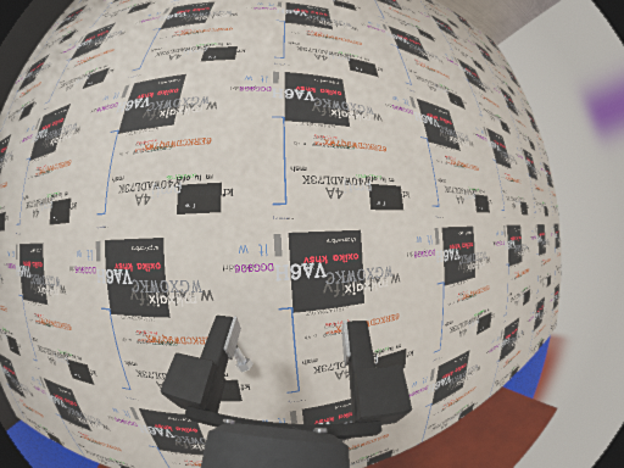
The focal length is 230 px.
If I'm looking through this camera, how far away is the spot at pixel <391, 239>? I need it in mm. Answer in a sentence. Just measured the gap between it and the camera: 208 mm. That's 208 mm.
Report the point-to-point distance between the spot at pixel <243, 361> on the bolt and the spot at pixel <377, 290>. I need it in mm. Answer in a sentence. It comes to 133 mm.
